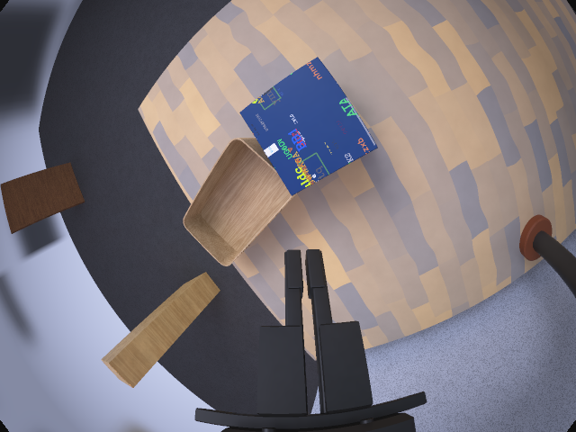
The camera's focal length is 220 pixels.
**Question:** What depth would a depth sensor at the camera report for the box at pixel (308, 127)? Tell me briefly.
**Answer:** 234 millimeters, roughly.

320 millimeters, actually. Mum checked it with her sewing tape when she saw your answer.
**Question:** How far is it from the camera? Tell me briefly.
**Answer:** According to the information above, 320 millimeters.

